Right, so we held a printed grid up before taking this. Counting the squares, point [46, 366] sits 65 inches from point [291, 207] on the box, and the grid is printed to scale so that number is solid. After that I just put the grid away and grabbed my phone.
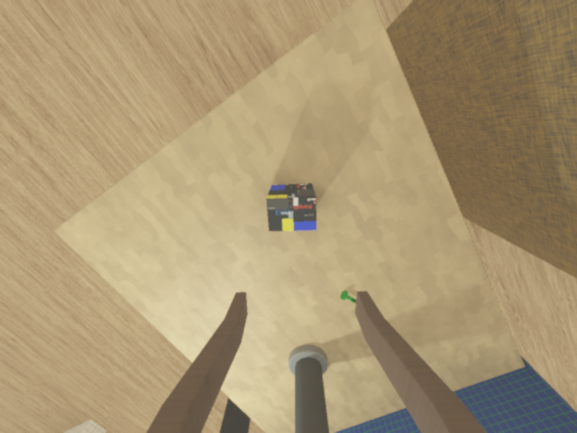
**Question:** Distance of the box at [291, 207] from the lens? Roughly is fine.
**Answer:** 10 inches

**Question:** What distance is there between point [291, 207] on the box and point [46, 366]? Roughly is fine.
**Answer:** 65 inches

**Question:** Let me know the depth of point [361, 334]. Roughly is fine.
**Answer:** 16 inches

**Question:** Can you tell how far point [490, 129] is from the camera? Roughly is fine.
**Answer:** 19 inches

